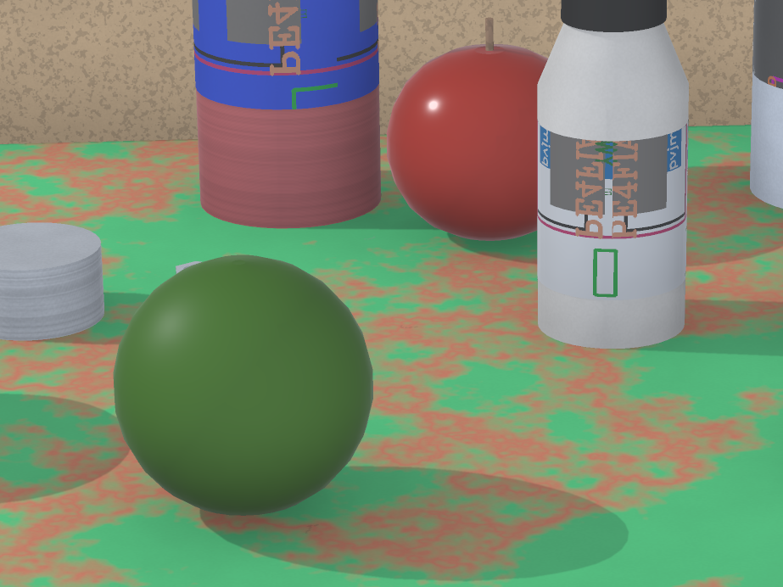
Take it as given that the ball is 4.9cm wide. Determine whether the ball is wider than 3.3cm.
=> Yes.
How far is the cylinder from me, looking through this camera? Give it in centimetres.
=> ~71.9cm.
